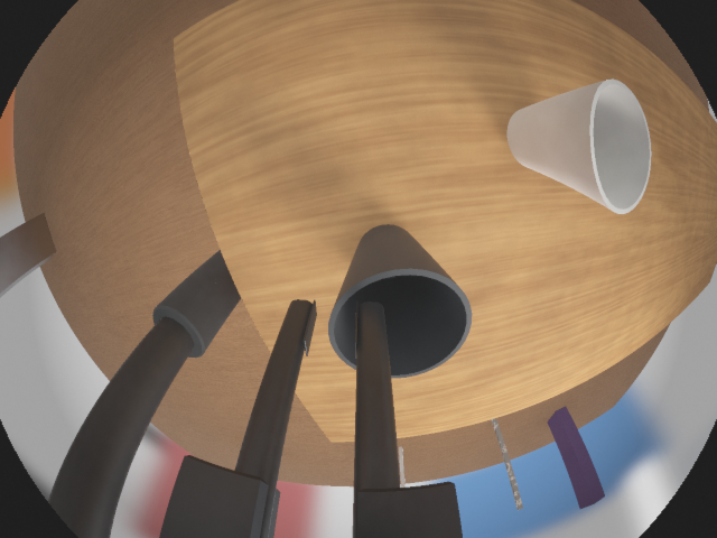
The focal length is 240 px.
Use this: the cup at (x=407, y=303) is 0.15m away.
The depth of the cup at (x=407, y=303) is 0.15m.
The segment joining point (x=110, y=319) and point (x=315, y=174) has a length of 2.143m.
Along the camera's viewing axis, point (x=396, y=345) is 0.126m out.
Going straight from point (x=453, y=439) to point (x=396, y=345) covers 2.155m.
